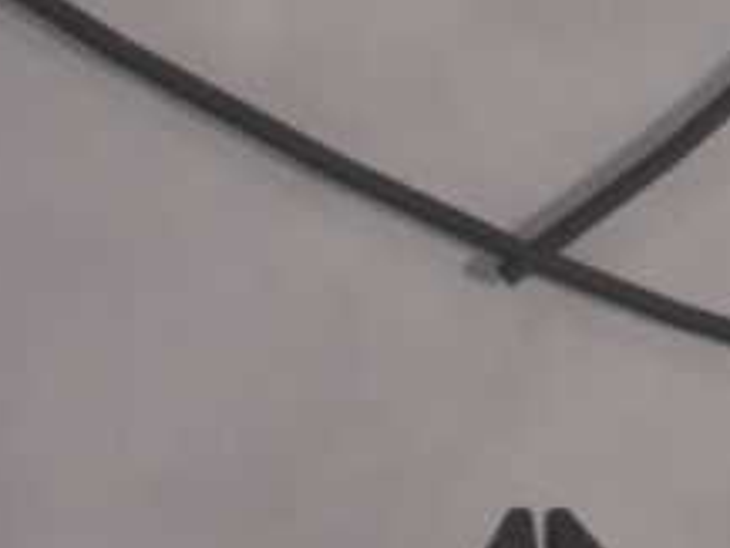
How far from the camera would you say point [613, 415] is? Approximately 23.3 centimetres.
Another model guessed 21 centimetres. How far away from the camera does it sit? Its depth is about 23.3 centimetres.
